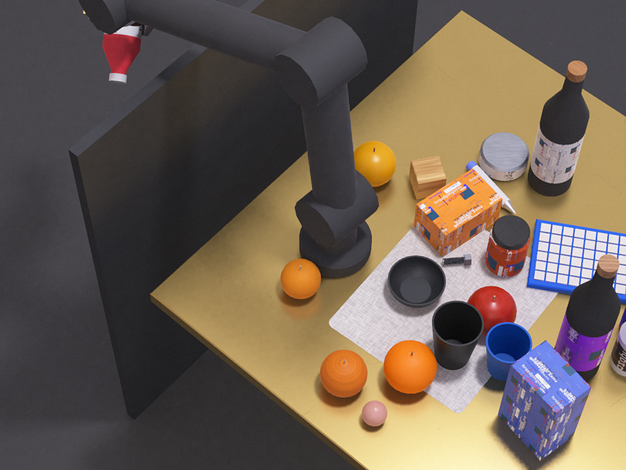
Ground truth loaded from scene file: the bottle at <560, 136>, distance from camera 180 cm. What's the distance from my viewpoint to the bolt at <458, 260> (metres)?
1.84 metres
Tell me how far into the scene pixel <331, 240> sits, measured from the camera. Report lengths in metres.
1.76 metres
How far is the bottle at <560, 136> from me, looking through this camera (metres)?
1.8 metres
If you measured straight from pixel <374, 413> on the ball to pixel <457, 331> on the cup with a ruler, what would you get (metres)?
0.15 metres
